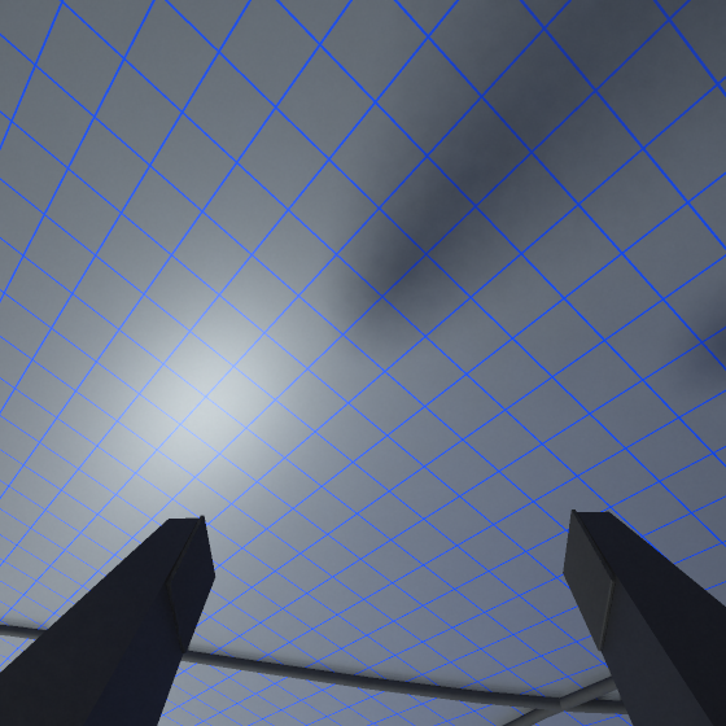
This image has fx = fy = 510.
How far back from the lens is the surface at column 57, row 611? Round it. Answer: I'd say 20 centimeters.
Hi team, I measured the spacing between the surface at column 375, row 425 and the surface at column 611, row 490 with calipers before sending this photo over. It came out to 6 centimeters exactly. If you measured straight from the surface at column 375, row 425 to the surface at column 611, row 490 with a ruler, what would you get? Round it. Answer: 6 centimeters, going by the figure you gave.
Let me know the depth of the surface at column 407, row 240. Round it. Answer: Depth: 10 centimeters.
